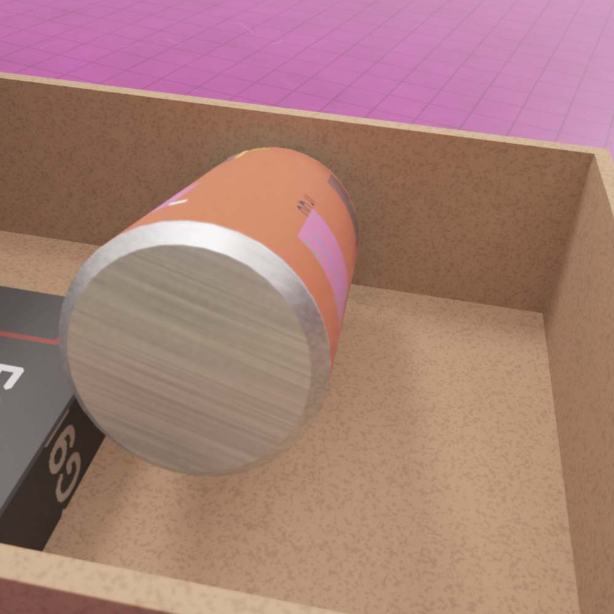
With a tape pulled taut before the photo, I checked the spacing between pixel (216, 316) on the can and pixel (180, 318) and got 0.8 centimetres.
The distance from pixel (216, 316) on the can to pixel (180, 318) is 0.8 centimetres.
